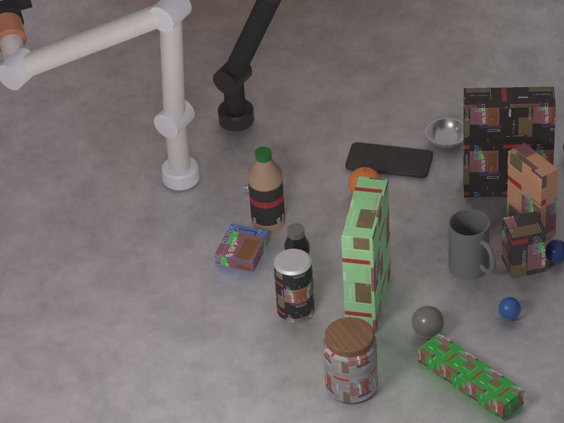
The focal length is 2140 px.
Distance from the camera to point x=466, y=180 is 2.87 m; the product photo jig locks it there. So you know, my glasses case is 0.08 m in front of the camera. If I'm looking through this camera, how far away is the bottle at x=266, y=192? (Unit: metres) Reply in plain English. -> That's 2.81 m.
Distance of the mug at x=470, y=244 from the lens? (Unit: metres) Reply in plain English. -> The depth is 2.73 m.
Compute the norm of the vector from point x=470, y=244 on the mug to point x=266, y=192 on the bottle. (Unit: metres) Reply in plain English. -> 0.28 m
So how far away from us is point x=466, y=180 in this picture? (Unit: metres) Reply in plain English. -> According to the information above, 2.87 m.
